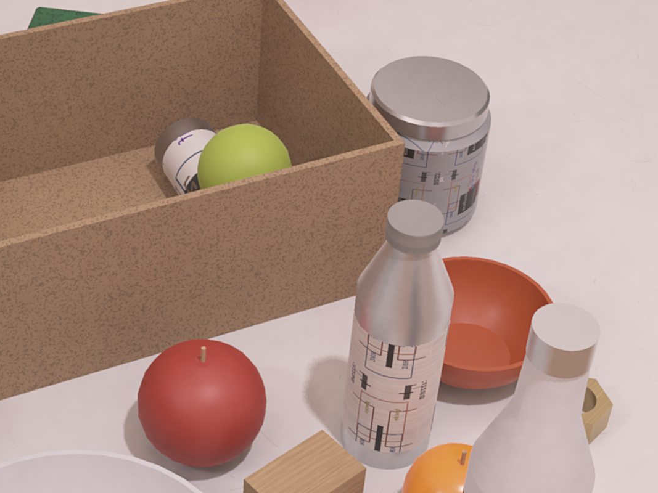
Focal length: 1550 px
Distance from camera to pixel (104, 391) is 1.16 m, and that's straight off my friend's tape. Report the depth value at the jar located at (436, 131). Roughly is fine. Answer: 1.24 m
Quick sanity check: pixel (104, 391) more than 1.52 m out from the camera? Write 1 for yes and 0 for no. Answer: 0
